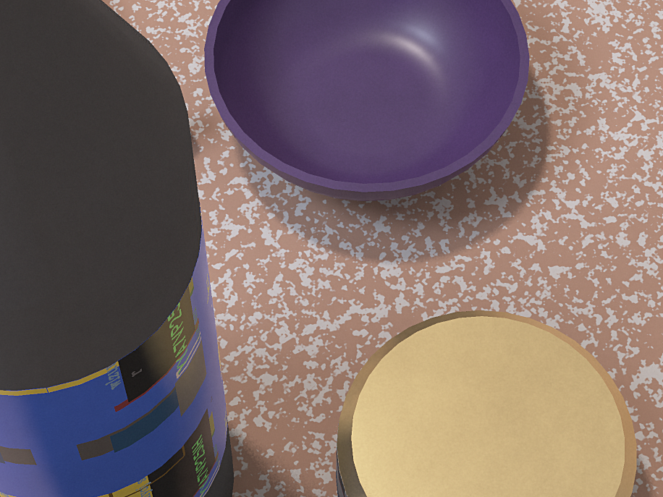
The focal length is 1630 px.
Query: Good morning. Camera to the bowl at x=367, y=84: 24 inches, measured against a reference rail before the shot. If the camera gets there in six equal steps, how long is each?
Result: 4 inches
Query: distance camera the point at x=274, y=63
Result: 24 inches
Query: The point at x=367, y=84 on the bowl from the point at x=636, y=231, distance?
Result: 4.5 inches
